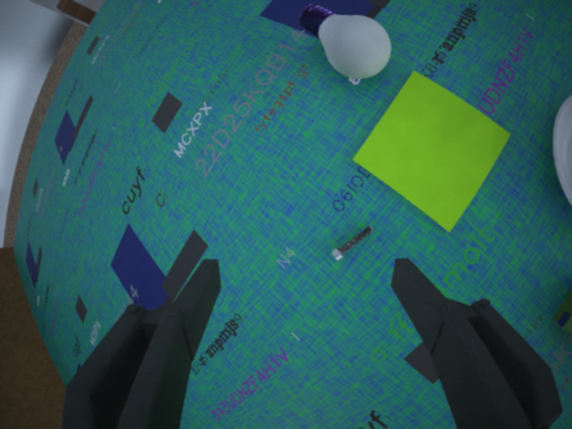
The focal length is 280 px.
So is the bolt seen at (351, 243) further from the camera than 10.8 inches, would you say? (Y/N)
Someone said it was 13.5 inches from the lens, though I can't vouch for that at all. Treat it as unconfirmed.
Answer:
N
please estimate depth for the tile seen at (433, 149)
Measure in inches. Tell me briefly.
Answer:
Close to 7.2 inches.
